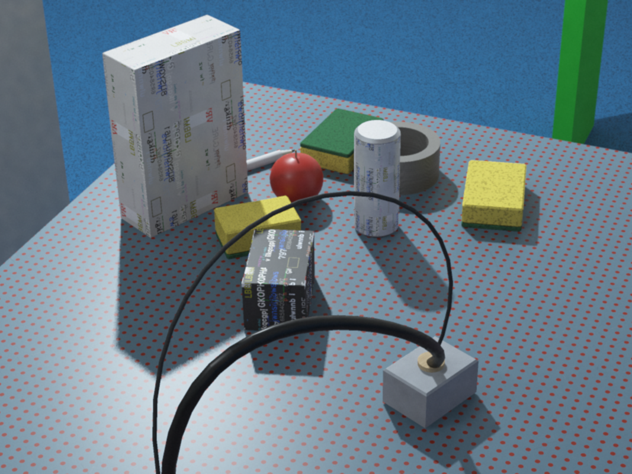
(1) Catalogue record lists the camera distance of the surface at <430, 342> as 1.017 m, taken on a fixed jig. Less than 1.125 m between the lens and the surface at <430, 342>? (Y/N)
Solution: Y.
